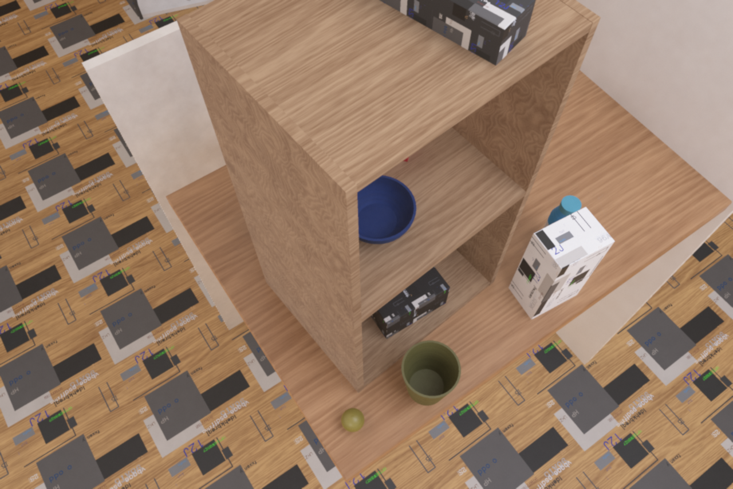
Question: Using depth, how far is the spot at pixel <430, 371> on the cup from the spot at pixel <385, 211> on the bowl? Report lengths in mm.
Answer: My estimate is 308 millimetres.

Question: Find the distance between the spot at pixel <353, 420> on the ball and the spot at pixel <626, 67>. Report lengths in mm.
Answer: My estimate is 802 millimetres.

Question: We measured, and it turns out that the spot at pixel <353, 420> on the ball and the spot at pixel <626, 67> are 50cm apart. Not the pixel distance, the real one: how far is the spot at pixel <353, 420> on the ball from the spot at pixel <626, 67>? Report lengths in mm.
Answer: According to the information above, 500 millimetres.

